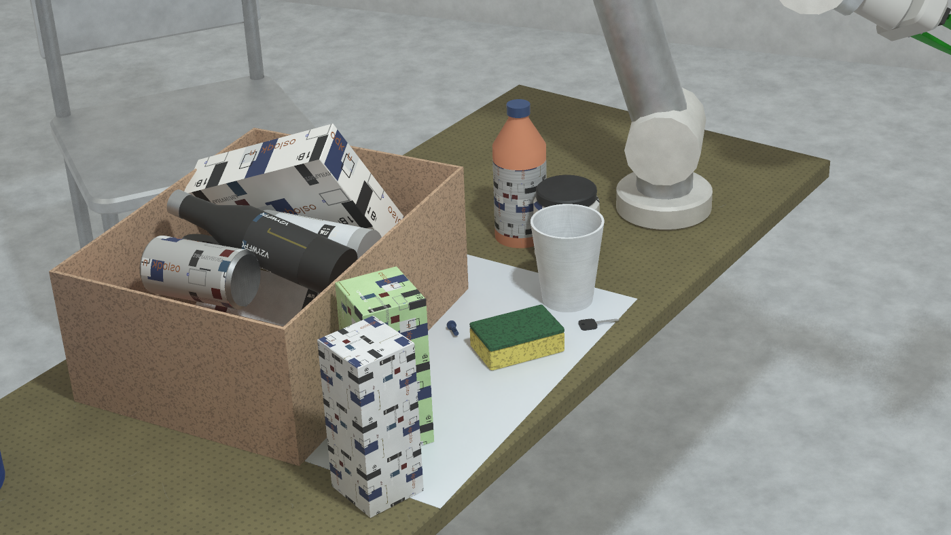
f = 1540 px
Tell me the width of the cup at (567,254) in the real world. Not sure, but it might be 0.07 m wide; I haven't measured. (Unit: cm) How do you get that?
Distance ≈ 184.2 cm
Edges: (536, 262), (599, 253)
Span in pixels = √((599 - 536)² + (262 - 253)²) = 64 px
Actual span = distance × span in pixels / focal length = 184.2 × 64 / 1540 = 7.7 cm
